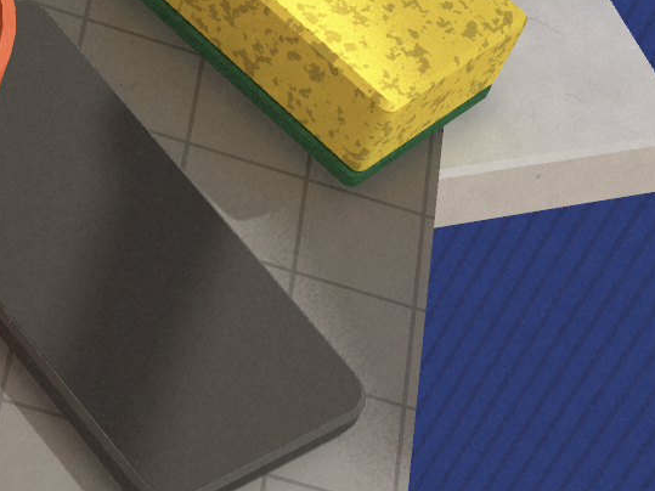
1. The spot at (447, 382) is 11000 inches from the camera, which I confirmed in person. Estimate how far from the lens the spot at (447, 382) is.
11000 inches can't be right. It looks like about 57.4 inches.
